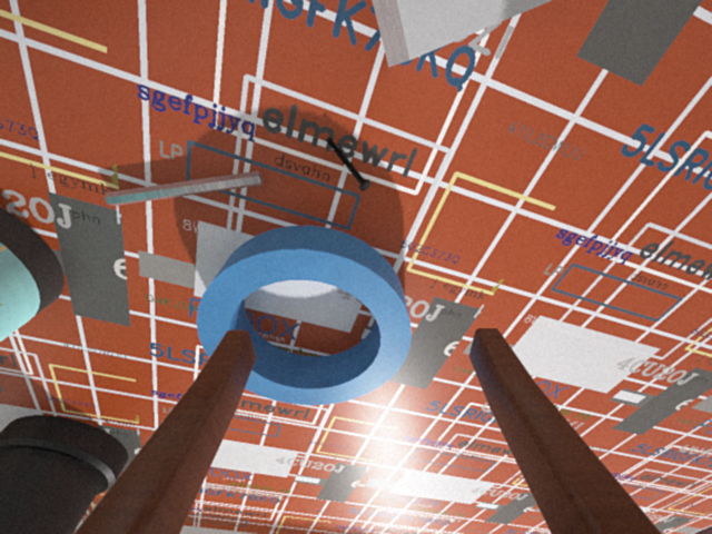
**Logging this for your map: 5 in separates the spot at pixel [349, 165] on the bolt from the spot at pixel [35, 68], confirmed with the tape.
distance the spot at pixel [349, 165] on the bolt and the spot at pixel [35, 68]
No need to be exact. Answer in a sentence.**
The segment joining the spot at pixel [349, 165] on the bolt and the spot at pixel [35, 68] has a length of 5 in.

